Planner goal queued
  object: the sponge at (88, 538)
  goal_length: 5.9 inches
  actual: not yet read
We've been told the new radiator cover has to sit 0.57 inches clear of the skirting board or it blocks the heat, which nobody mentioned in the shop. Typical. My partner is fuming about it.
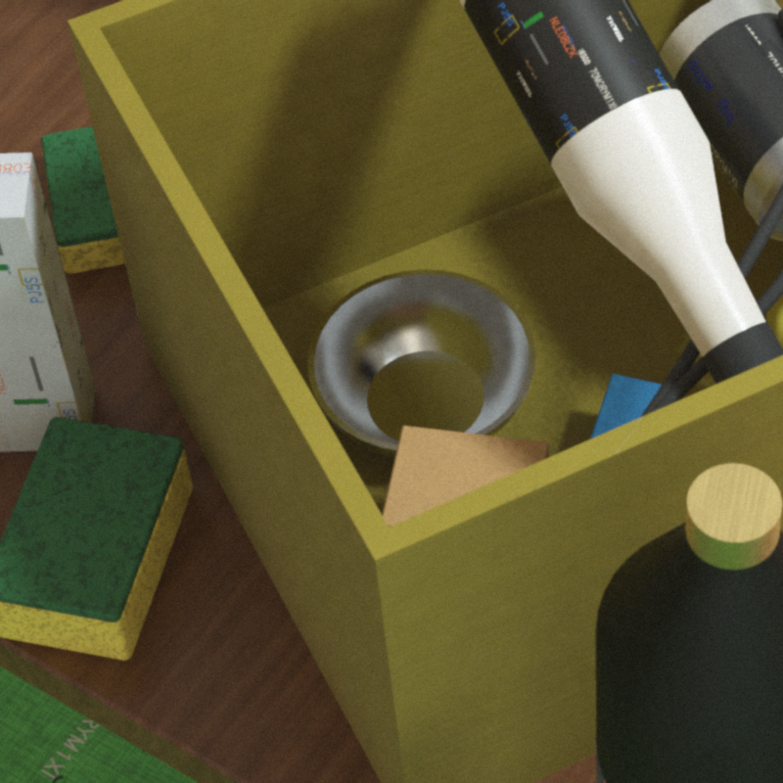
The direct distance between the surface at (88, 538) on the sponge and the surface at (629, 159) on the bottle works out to 12.1 inches.
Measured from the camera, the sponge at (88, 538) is 44.5 inches away.
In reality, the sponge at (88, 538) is 2.8 inches wide.
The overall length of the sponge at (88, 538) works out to 4.1 inches.
